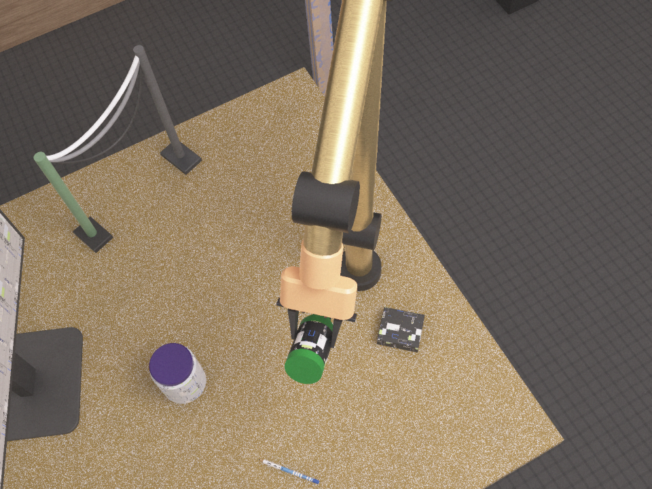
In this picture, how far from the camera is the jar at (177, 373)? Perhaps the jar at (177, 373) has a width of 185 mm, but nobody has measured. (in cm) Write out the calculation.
Actual size: about 8.6 cm
Edges: (159, 388), (195, 357)
Apparent size = sqrt((195 - 159)^2 + (388 - 357)^2) = 48 px
Focal length: about 760 px
Depth = focal length * actual size / apparent size = 760 * 8.6 / 48 = 136.2 cm
